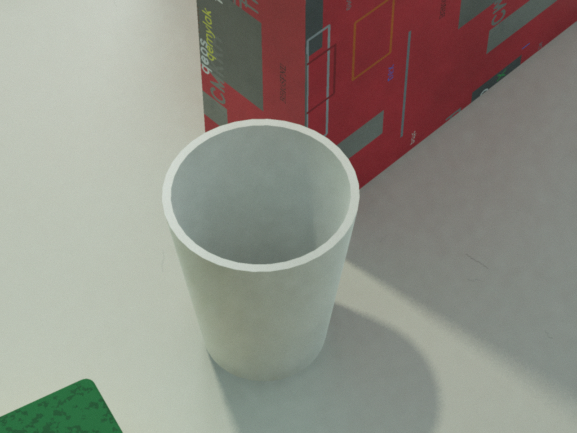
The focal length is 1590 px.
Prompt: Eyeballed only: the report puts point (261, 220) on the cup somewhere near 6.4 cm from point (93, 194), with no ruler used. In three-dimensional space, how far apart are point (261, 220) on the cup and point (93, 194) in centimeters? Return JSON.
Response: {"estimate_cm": 9.1}

